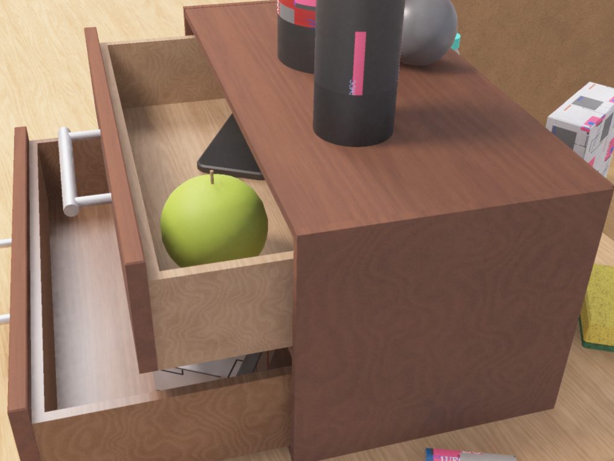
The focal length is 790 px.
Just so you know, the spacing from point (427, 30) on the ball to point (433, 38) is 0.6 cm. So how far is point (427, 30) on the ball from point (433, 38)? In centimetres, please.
0.6
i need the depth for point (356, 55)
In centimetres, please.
37.8
